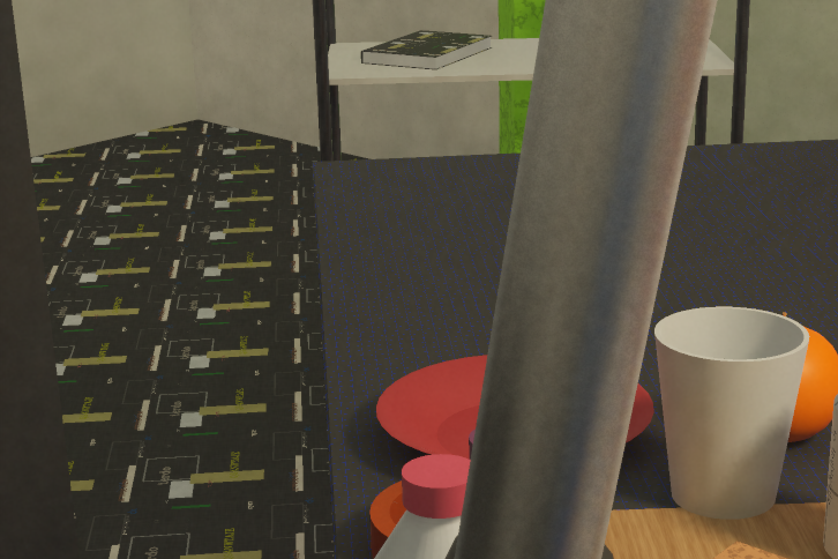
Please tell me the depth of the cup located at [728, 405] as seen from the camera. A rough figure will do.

About 86 cm.

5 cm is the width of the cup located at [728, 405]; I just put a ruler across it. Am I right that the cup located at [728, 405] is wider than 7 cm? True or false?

False.

